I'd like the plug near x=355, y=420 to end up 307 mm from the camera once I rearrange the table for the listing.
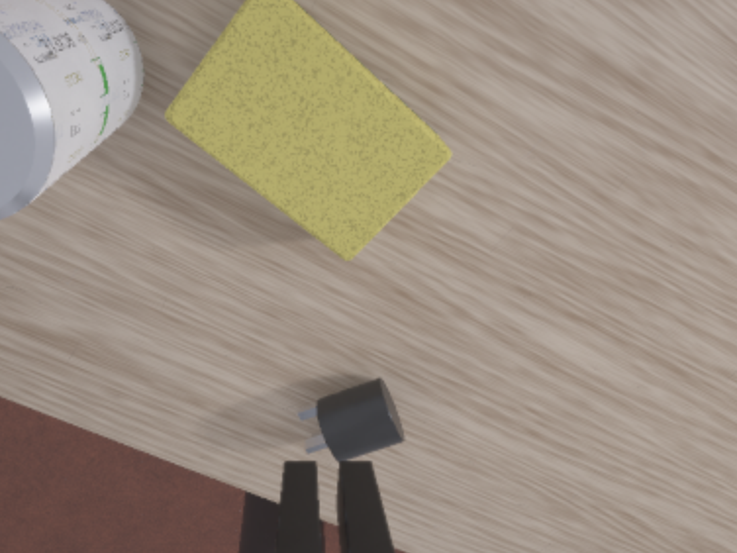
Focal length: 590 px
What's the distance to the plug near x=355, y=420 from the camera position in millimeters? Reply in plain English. About 337 mm from the camera.
